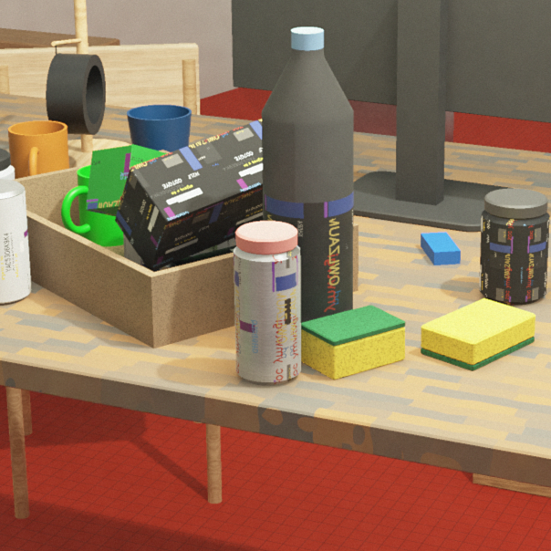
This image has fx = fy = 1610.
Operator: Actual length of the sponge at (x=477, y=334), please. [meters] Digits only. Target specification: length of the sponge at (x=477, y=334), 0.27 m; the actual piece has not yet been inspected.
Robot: 0.11
